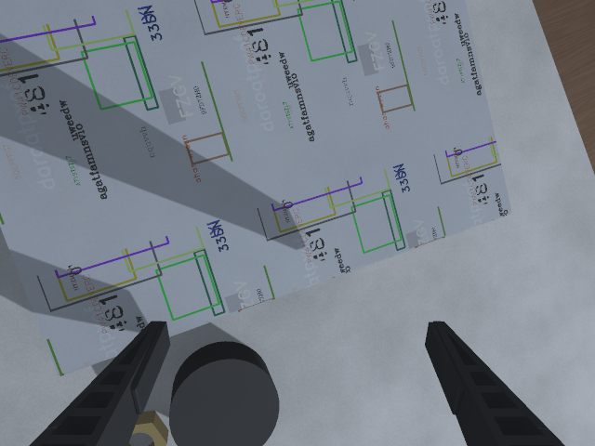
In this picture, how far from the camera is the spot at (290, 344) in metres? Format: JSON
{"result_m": 0.187}

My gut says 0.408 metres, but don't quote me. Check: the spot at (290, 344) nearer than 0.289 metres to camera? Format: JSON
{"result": true}

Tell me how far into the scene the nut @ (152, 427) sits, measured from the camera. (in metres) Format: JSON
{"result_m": 0.164}

